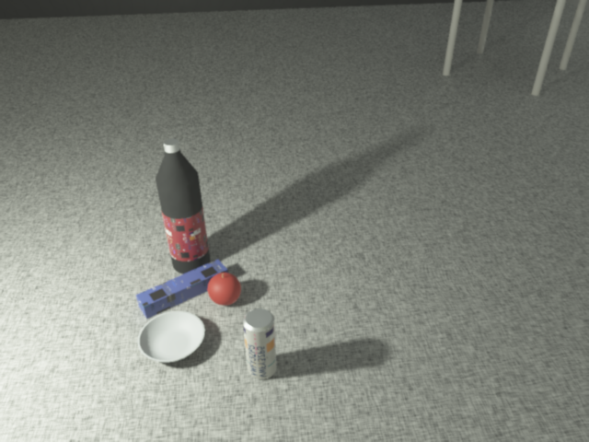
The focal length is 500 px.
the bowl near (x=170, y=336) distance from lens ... 98.3 centimeters
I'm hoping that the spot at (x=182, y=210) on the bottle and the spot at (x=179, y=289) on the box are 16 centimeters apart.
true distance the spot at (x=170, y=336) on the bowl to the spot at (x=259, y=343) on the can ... 23.4 centimeters
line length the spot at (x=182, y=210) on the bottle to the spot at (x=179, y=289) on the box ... 16.6 centimeters
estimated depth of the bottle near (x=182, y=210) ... 103.6 centimeters
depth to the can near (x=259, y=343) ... 84.2 centimeters
